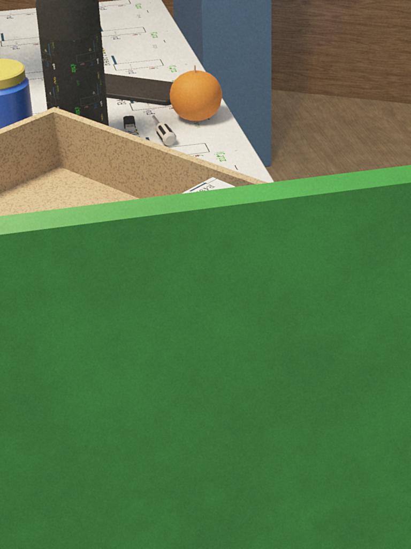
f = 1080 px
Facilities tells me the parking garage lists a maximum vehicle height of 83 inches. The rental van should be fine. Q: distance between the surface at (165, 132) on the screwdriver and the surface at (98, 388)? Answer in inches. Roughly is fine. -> 32 inches.
